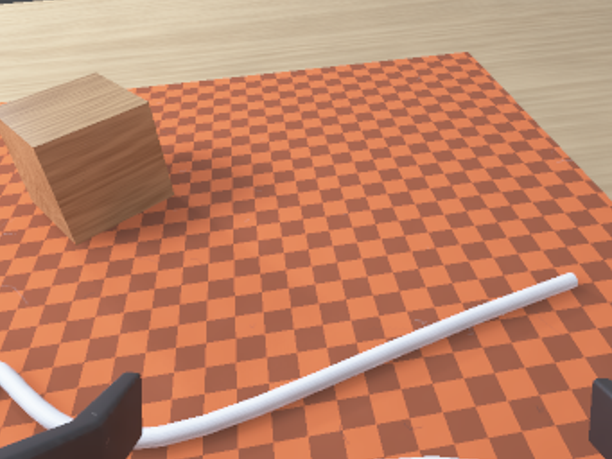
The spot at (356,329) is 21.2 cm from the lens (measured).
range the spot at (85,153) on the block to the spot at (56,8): 41.4 cm
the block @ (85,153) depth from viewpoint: 24.8 cm
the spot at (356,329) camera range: 21.2 cm
